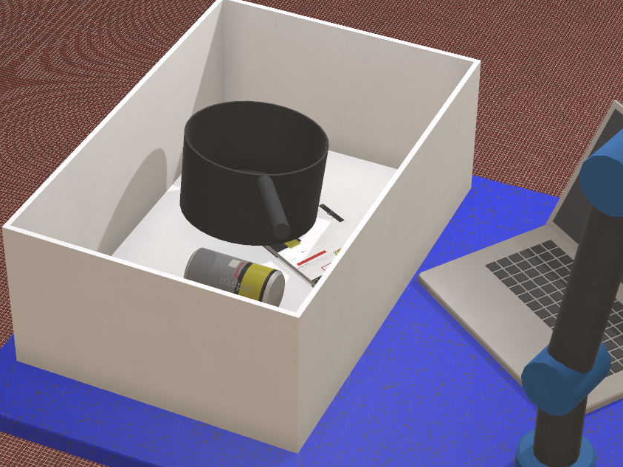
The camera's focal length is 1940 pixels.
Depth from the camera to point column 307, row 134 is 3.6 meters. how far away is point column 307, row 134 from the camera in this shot 3.6 meters
